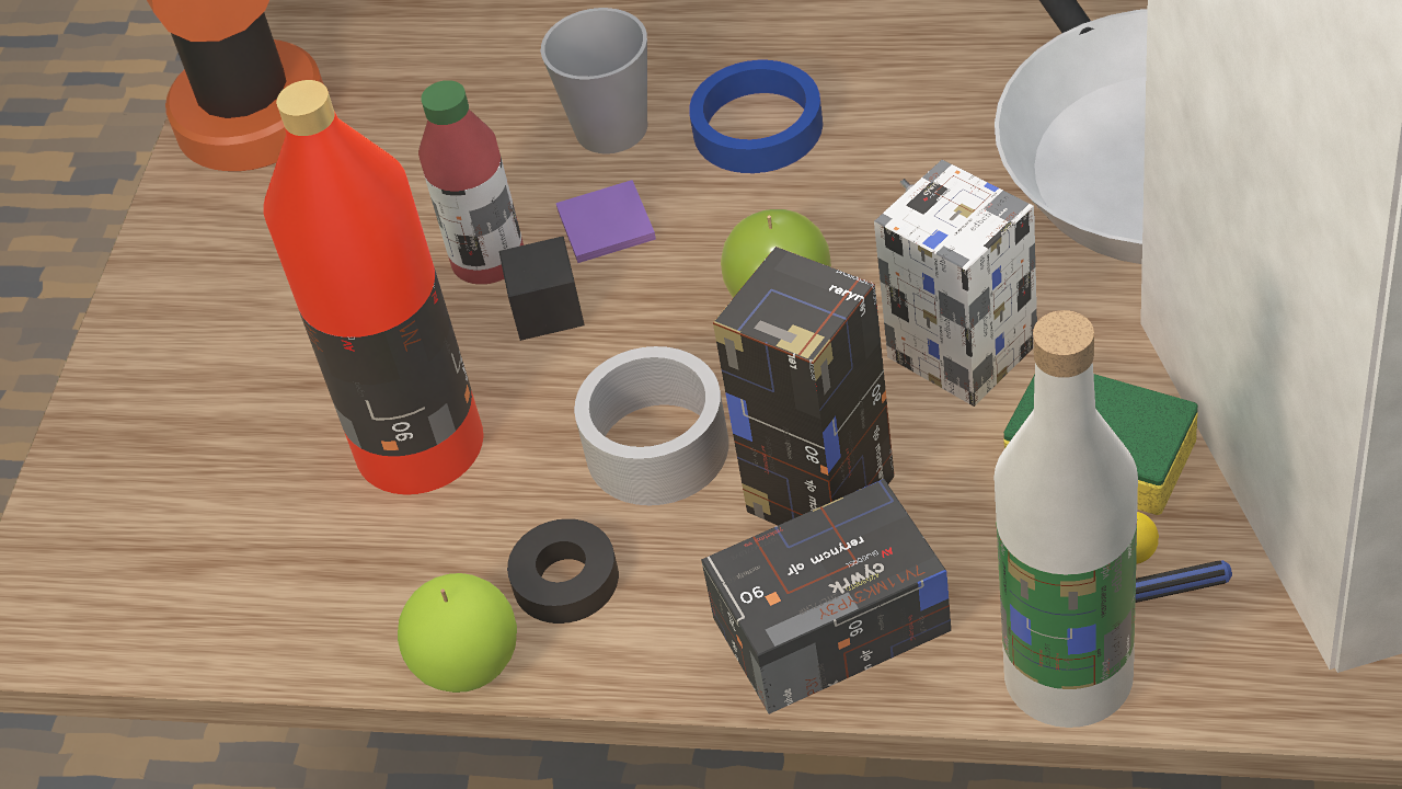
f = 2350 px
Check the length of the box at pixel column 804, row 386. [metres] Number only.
0.16

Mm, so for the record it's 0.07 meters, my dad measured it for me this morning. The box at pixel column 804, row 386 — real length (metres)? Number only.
0.07

